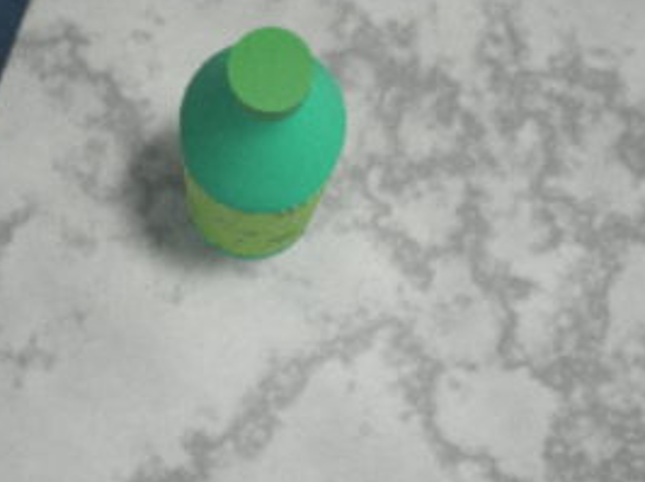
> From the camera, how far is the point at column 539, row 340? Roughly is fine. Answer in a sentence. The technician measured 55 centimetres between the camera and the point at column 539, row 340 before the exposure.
The point at column 539, row 340 has a depth from the camera of 55 centimetres.
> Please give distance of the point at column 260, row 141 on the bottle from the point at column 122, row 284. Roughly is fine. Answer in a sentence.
Going straight from the point at column 260, row 141 on the bottle to the point at column 122, row 284 covers 18 centimetres.
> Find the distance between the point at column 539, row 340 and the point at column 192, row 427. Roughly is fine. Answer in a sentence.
Taking depth into account, the point at column 539, row 340 and the point at column 192, row 427 are 18 centimetres apart.
